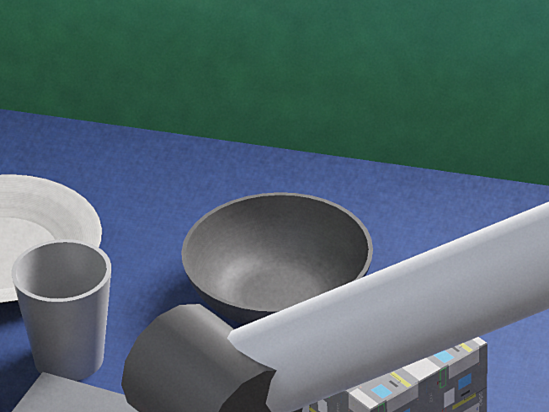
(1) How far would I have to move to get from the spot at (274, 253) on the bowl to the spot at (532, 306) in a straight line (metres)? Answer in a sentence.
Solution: Measured point to point, the spot at (274, 253) on the bowl and the spot at (532, 306) are 0.65m apart.
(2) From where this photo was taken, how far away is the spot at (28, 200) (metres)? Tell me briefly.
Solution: The scene depth at the spot at (28, 200) is 2.65m.
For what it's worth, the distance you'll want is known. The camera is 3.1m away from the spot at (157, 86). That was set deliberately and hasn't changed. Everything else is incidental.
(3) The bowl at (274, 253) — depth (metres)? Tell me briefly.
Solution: The scene depth at the bowl at (274, 253) is 2.85m.
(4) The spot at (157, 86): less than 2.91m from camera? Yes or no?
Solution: no
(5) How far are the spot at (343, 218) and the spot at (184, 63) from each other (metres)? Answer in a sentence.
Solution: A straight line from the spot at (343, 218) to the spot at (184, 63) would be 0.3m long.
